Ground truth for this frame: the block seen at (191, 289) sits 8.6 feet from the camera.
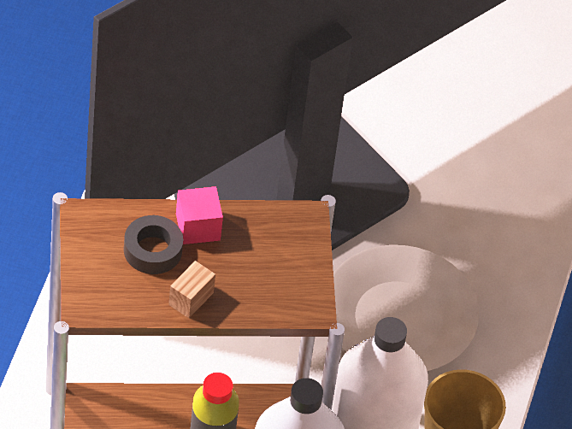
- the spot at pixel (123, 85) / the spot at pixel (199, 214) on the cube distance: 0.5 feet
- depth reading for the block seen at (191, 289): 8.6 feet
